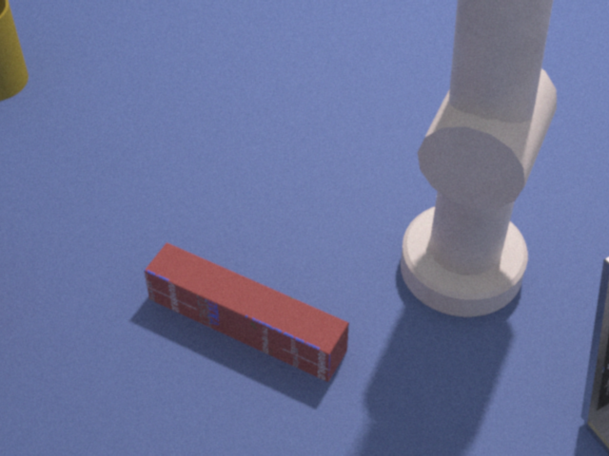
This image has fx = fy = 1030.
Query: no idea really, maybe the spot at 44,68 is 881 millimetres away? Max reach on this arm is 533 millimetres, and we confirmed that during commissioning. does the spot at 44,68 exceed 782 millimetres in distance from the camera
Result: Yes.
